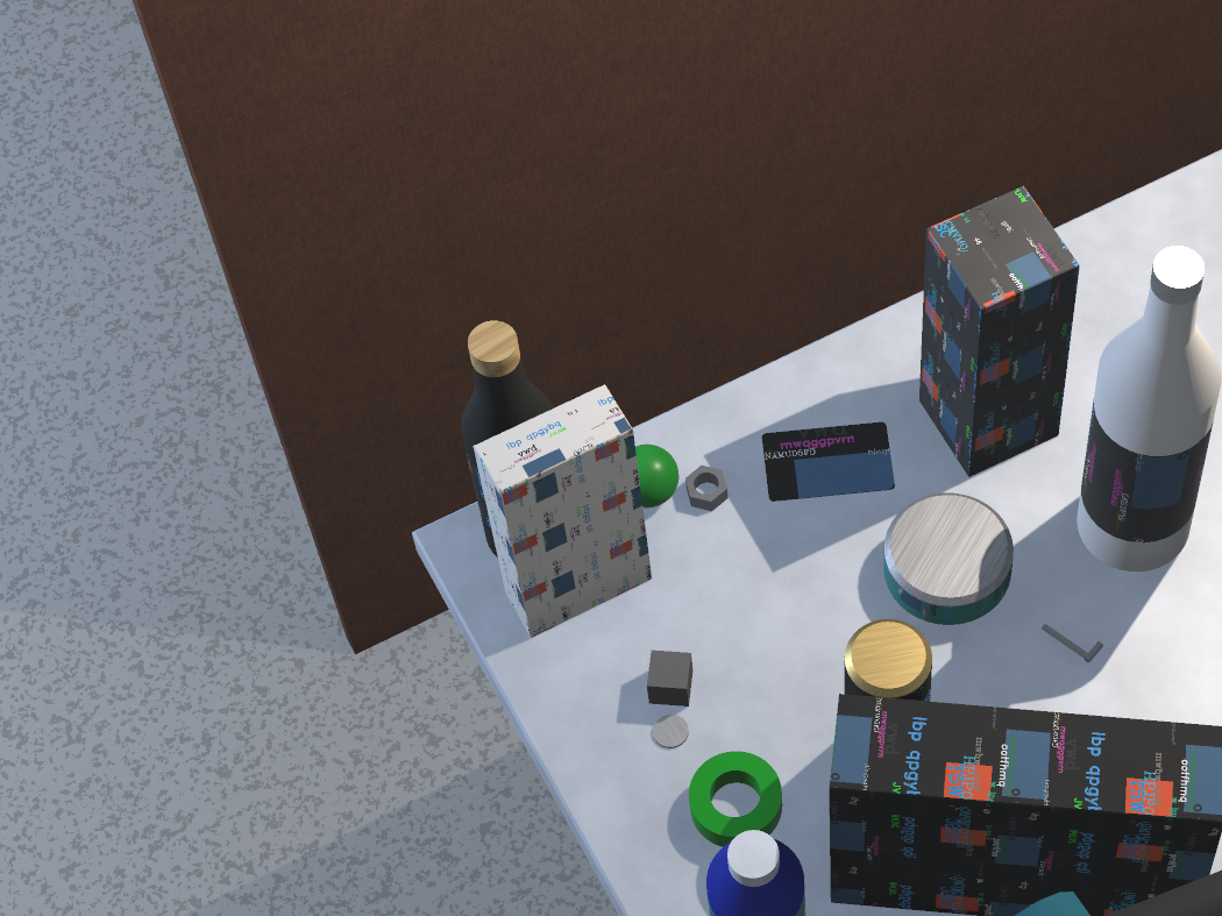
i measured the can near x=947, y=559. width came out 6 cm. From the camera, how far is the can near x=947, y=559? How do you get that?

Physical size = 6.0 cm (your figure)
Opposite edges: (883, 558), (1011, 558)
Apparent size = 1011 - 883 = 128 px
Focal length ≈ 2800 px
Distance from the camera = focal length × physical size / apparent size = 2800 × 6.0 / 128 = 131.2 cm
